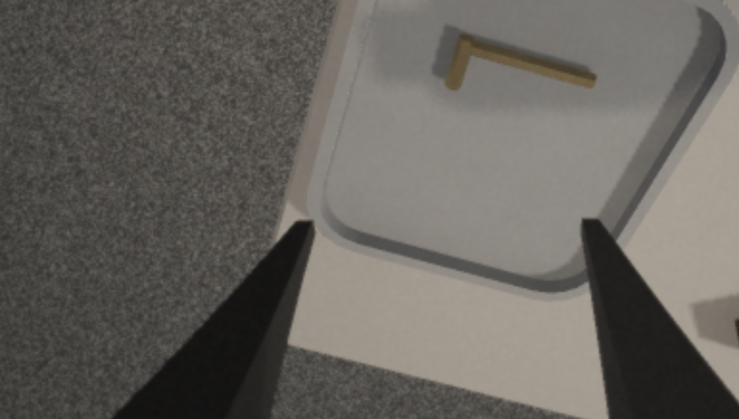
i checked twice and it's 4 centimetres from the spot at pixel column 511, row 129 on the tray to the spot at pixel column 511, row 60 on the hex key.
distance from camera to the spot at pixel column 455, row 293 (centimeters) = 40
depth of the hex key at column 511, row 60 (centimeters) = 29
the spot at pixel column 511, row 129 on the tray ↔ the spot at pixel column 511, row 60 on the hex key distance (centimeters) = 4
